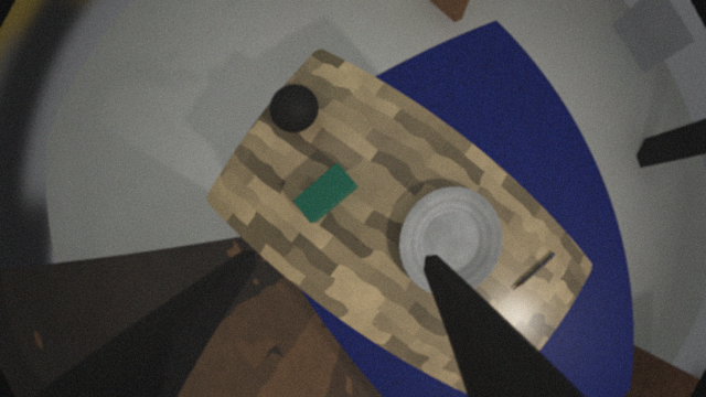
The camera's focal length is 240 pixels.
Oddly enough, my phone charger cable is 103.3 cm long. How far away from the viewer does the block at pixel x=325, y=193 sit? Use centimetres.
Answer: 29.2 cm
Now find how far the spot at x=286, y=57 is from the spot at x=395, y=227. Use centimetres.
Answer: 133.3 cm
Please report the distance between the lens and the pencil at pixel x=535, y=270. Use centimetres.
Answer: 28.2 cm
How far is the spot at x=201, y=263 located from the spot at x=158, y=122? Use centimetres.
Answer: 148.4 cm
